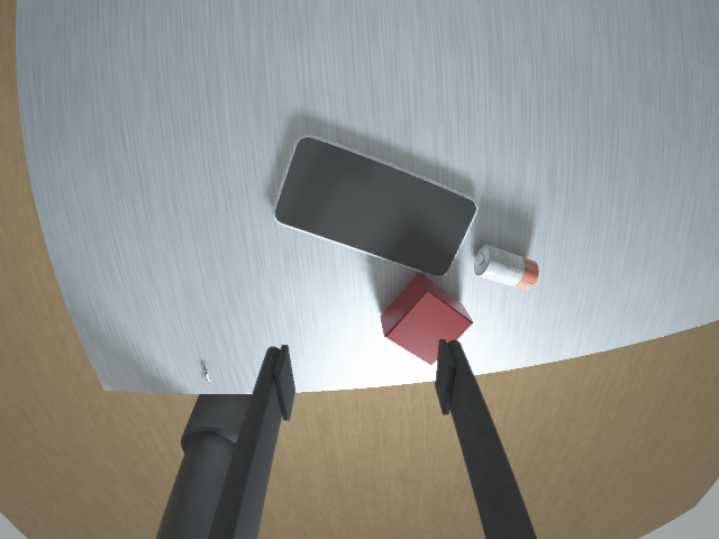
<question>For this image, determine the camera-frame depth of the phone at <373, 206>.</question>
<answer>Close to 27.3 centimeters.</answer>
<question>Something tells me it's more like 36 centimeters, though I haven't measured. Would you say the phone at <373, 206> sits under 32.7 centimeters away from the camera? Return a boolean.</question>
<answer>True</answer>
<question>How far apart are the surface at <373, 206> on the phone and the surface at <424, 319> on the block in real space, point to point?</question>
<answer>About 9.4 centimeters apart.</answer>
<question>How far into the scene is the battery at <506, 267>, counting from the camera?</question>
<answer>28 centimeters, roughly.</answer>
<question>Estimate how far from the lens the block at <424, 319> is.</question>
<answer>It's 28.3 centimeters away.</answer>
